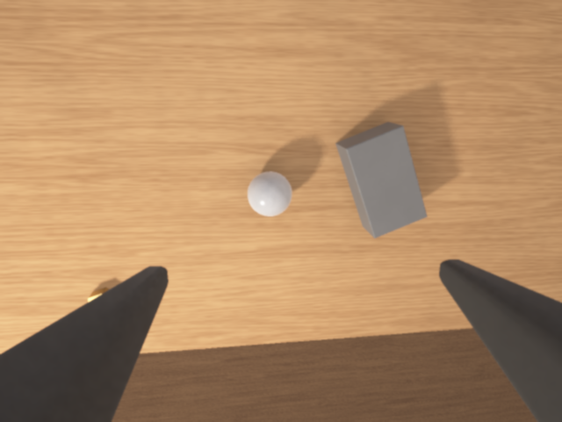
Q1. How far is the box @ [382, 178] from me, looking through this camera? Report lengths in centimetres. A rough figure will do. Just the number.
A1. 39

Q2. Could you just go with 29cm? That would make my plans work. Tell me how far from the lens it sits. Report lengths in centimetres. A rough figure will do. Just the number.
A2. 39

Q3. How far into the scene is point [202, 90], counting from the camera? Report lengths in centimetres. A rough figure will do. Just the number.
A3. 38

